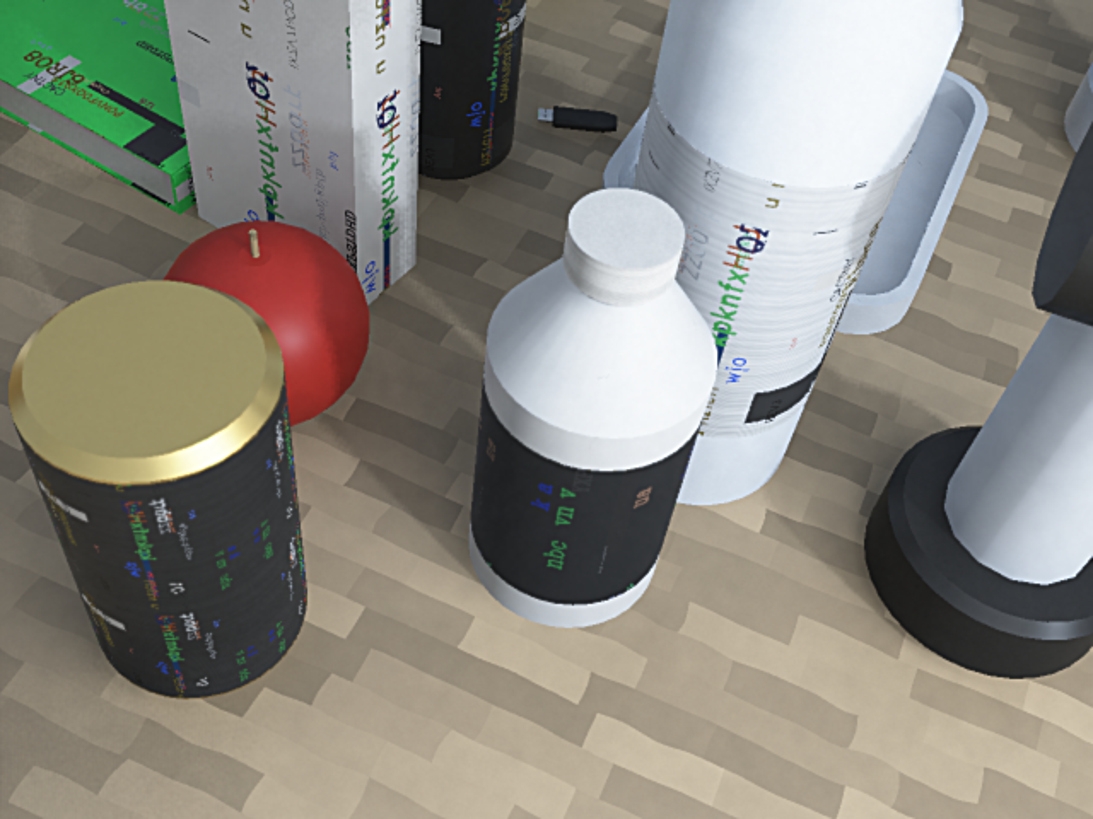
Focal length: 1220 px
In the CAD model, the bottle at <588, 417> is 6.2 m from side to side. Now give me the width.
About 6.2cm, going by the photo. Is 6.2 m a typo?
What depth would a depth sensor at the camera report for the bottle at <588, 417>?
The camera is 32.4cm from the bottle at <588, 417>.
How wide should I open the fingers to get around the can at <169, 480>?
Probably around 6.3cm.
